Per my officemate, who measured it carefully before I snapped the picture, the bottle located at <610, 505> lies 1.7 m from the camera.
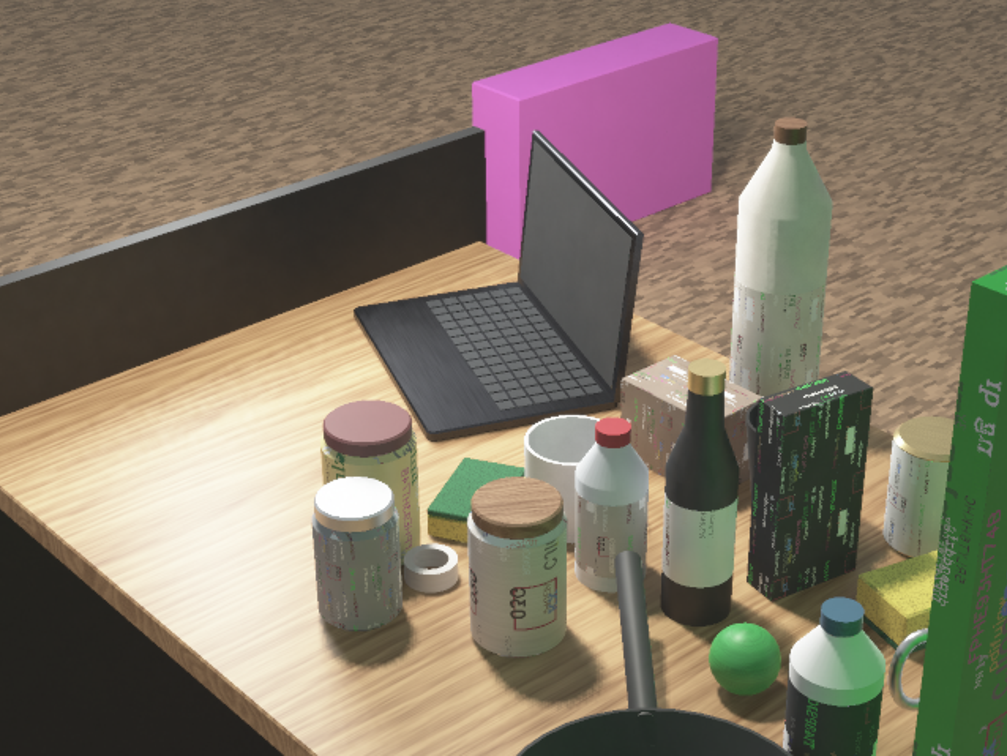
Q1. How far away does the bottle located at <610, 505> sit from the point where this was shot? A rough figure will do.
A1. It's 1.7 m away.

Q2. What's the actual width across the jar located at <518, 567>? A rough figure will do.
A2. 0.1 m wide.

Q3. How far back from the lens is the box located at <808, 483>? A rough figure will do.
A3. Depth: 1.7 m.

